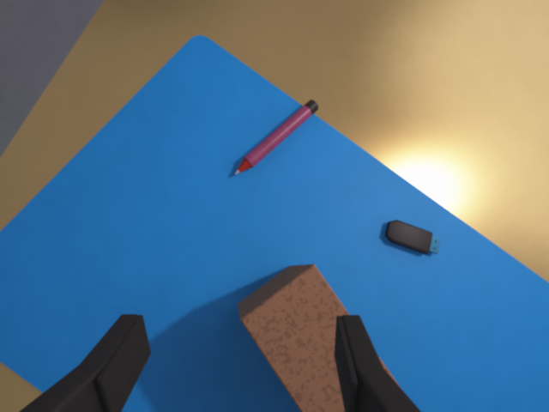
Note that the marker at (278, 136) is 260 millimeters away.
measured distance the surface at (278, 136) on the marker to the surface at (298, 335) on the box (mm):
163
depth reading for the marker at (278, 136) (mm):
260
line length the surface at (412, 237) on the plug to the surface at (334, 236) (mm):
69
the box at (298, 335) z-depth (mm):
164
